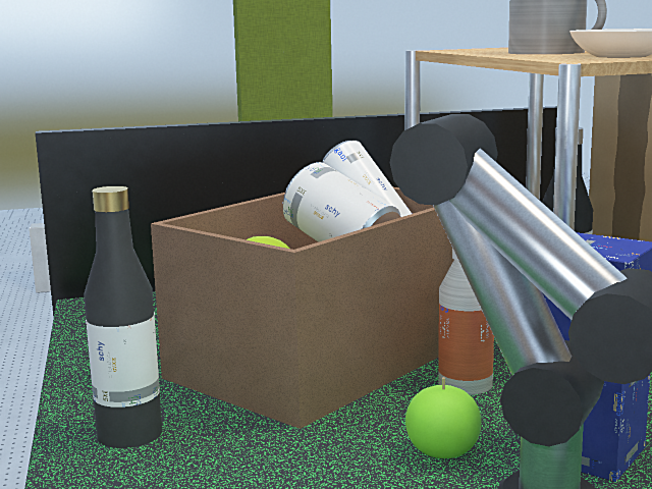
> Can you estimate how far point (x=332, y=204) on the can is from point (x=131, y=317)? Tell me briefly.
Around 242 millimeters.
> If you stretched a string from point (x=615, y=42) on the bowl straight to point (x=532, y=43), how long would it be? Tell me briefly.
Straight line: 144 millimeters.
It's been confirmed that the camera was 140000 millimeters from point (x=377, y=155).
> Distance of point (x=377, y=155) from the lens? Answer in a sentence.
It looks closer to 1376 millimeters, so I'd double-check that 140000 millimeters.
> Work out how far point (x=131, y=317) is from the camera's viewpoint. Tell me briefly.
About 802 millimeters from the camera.
